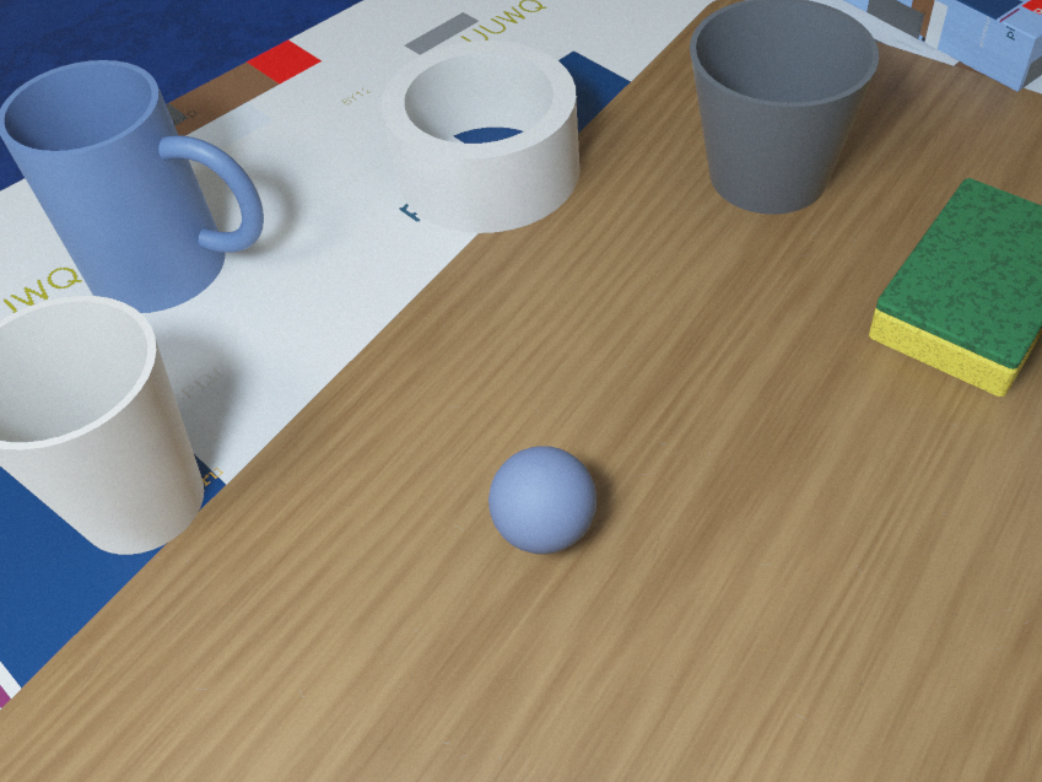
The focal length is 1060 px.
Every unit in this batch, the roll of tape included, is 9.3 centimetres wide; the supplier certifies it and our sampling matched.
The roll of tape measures 9.3 centimetres across.
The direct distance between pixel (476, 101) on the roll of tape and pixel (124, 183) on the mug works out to 19.8 centimetres.
